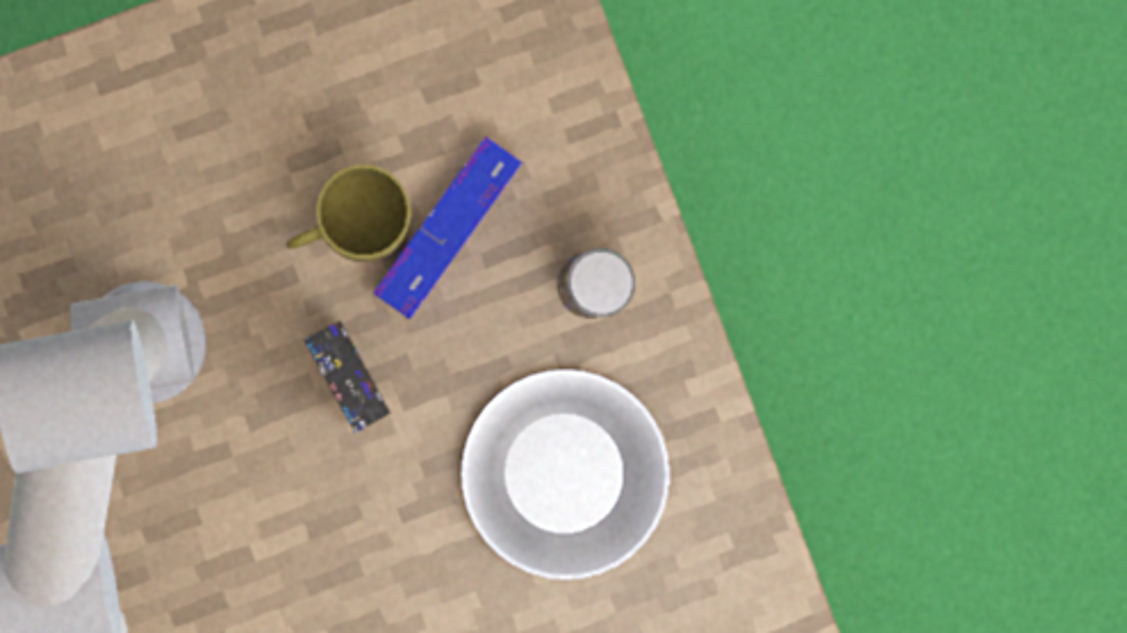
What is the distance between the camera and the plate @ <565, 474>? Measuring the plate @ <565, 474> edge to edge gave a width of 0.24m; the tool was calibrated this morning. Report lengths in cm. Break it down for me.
True span = 24.0 cm (your figure)
Edge pixels: (492, 401), (636, 545)
Span in the image = √((636 − 492)² + (545 − 401)²) = 204 px
Focal length ≈ 2440 px
Depth = focal length × true span / span in the image = 2440 × 24.0 / 204 = 287.1 cm
